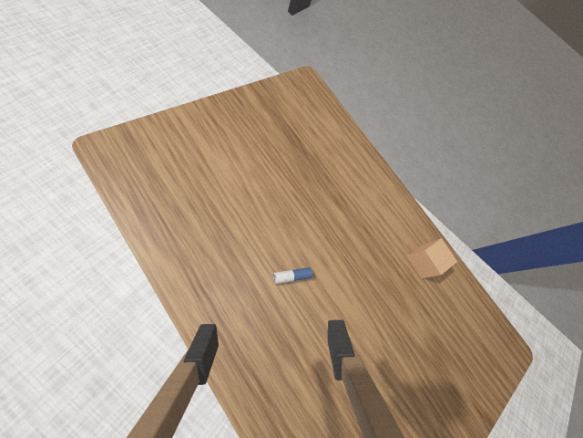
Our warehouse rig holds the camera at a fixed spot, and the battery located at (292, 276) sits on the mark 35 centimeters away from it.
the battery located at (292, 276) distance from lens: 35 centimeters
